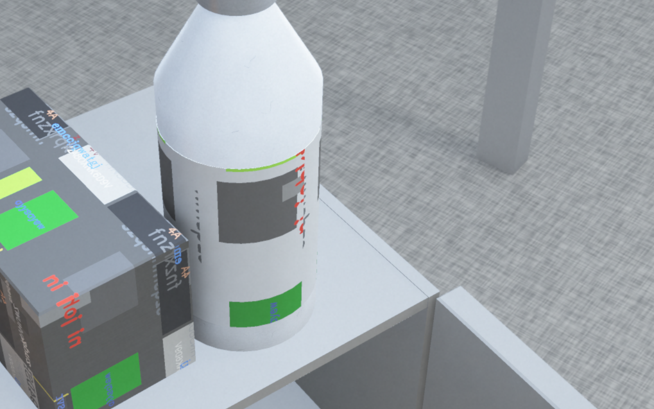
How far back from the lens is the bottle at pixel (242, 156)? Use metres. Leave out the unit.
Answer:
0.456
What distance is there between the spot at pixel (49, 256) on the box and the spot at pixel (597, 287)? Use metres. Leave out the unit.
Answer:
1.86
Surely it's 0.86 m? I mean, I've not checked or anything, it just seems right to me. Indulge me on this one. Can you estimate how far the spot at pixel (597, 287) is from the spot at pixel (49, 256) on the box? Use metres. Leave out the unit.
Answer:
1.86
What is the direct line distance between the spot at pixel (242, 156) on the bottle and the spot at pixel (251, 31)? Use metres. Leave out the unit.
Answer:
0.046
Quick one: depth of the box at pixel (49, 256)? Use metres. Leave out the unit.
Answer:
0.466
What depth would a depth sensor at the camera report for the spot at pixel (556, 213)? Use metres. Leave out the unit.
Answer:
2.371
